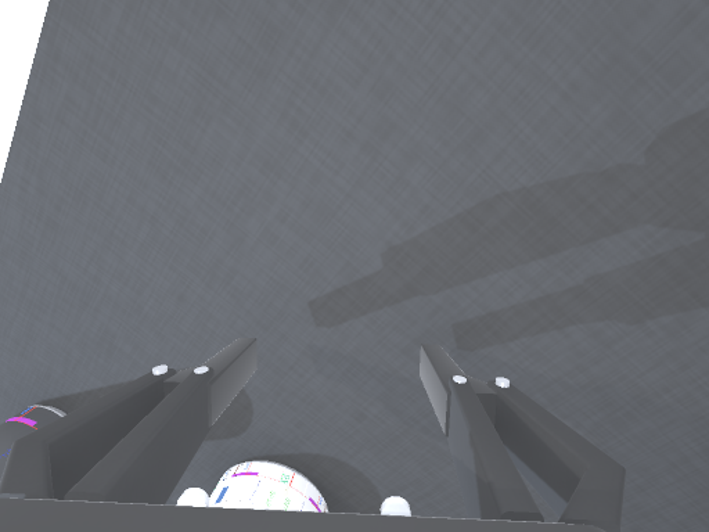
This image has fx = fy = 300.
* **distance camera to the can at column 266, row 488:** 18.9 cm
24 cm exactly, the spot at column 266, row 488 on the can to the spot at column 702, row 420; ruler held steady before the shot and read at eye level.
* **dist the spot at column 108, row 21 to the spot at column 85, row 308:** 16 cm
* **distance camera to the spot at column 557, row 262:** 13.5 cm
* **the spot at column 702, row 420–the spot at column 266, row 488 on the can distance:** 24 cm
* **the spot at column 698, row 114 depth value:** 11 cm
